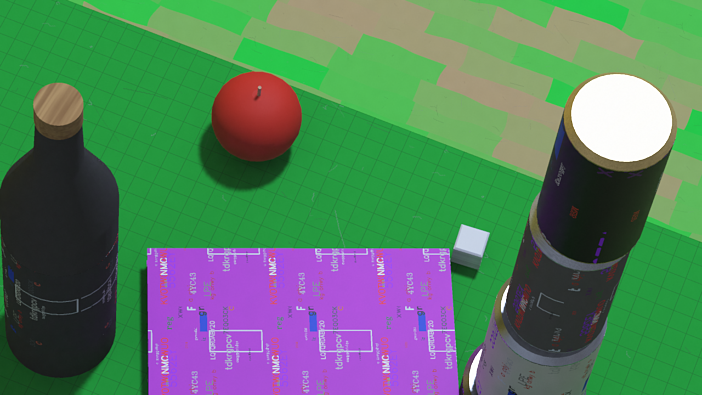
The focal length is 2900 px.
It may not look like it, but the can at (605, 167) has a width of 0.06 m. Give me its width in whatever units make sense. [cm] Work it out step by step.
Physical size = 6.0 cm (from the question)
So the width is 6.0 cm.
